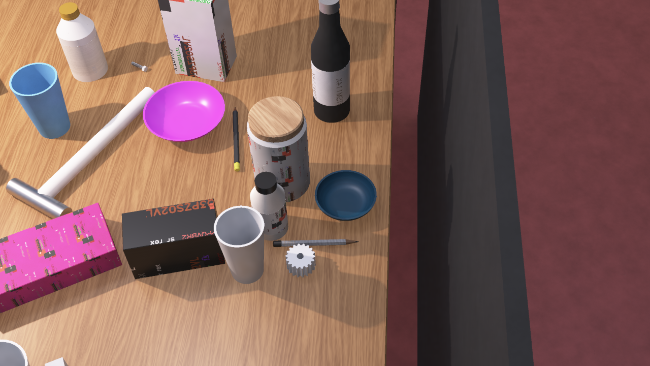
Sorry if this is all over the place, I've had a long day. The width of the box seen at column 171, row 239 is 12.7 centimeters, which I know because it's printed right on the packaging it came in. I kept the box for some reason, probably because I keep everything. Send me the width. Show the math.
Physical size = 12.7 cm (given)
No estimate is needed, so the answer is 12.7 cm.
